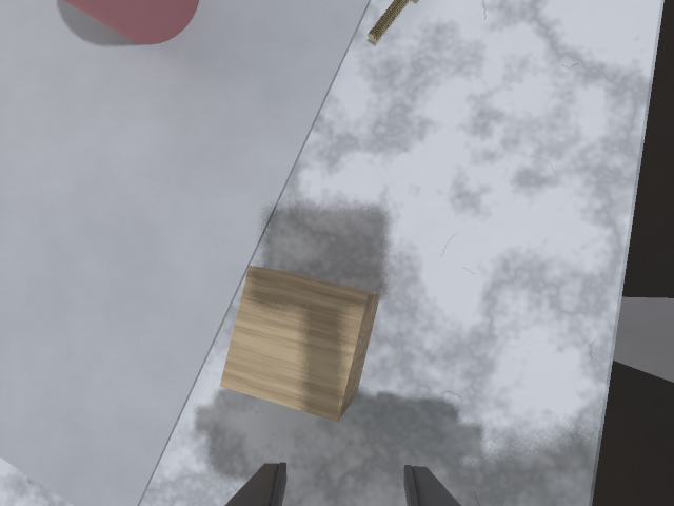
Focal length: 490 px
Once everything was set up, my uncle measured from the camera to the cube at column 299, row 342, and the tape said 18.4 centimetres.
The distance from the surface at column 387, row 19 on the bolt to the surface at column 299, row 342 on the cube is 15.5 centimetres.
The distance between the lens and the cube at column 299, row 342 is 18.4 centimetres.
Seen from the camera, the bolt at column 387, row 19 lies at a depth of 22.9 centimetres.
